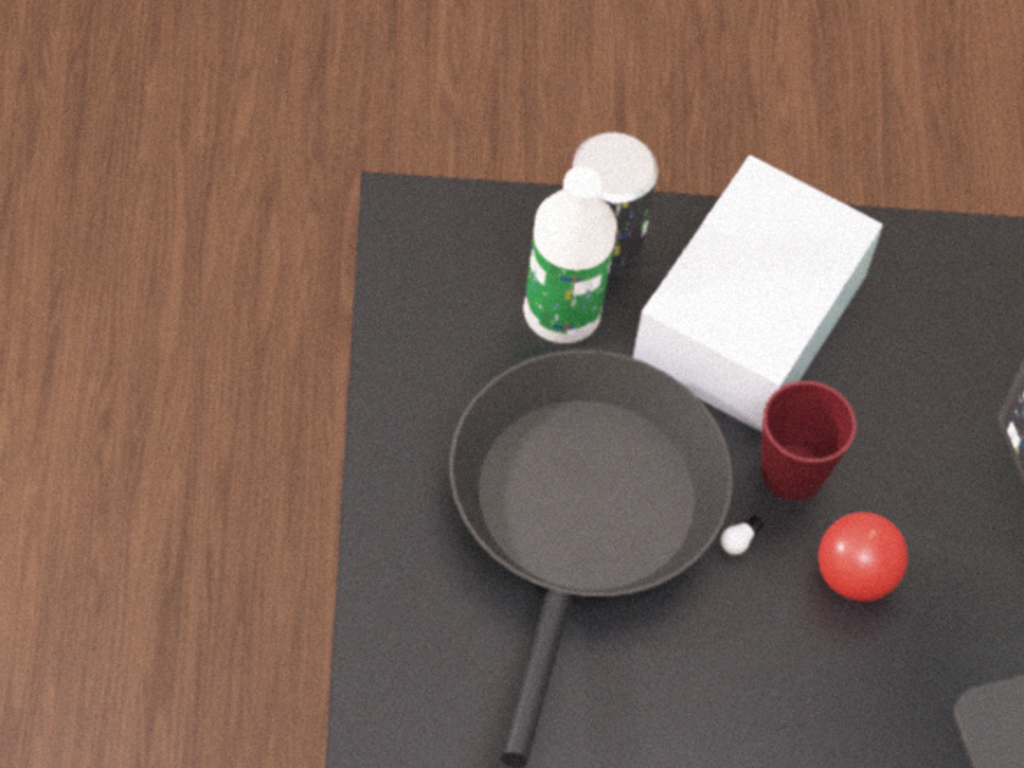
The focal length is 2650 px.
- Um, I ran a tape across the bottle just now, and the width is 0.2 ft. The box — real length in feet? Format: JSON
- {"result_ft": 0.6}
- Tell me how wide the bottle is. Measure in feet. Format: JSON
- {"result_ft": 0.2}
